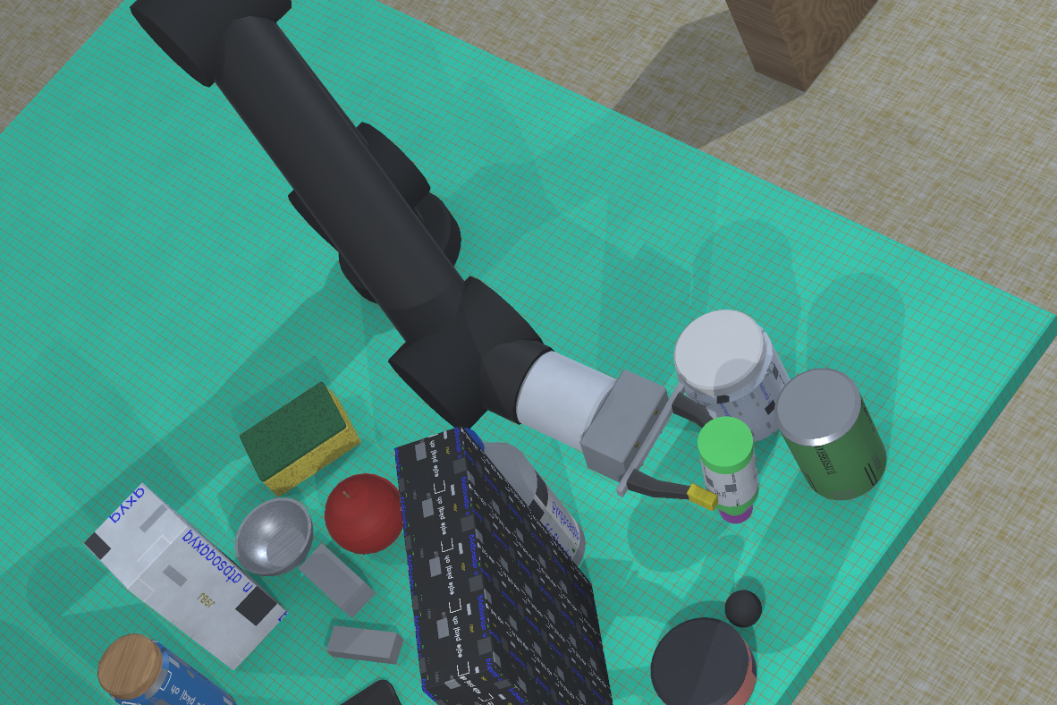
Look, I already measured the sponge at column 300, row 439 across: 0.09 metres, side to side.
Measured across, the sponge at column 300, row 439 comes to 0.09 metres.
